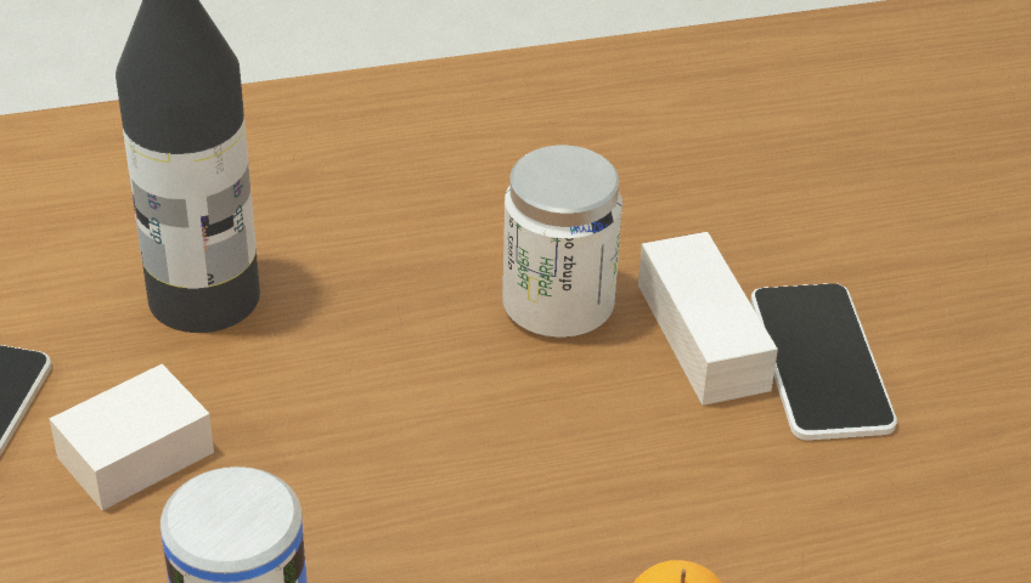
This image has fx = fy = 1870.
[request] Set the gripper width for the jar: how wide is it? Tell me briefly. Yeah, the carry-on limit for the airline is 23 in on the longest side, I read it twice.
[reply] Something like 2.9 in.
